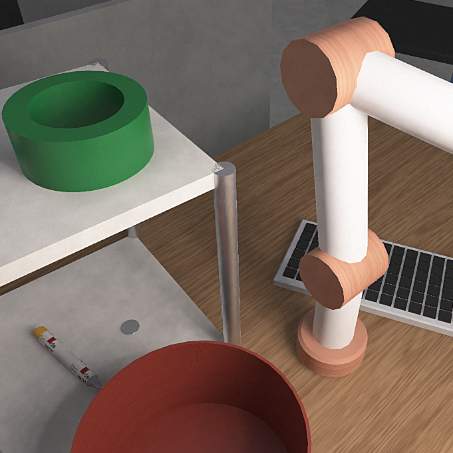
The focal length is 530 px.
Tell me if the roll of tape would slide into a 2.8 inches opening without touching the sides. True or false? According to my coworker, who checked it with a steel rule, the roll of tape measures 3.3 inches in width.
False.
